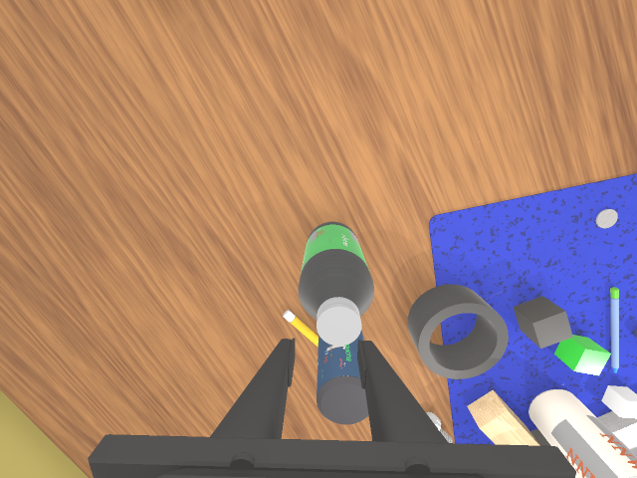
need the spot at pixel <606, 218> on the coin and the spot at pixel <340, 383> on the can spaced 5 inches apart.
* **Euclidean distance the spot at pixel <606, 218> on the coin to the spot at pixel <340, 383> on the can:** 14 inches
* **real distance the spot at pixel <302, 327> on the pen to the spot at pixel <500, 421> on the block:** 11.2 inches
